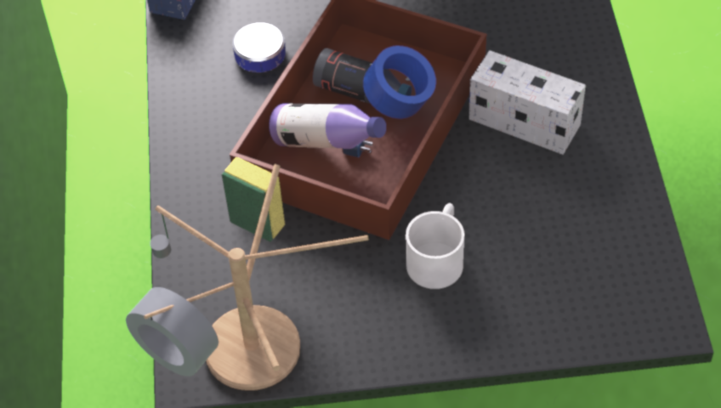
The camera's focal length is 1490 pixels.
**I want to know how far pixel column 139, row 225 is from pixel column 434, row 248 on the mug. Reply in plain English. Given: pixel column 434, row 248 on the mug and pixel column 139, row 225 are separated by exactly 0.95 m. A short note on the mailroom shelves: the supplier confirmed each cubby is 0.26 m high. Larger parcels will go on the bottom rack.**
From pixel column 434, row 248 on the mug to pixel column 139, row 225 it is 0.95 m.

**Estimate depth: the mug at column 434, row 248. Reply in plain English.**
The camera sees the mug at column 434, row 248 at a depth of 2.06 m.

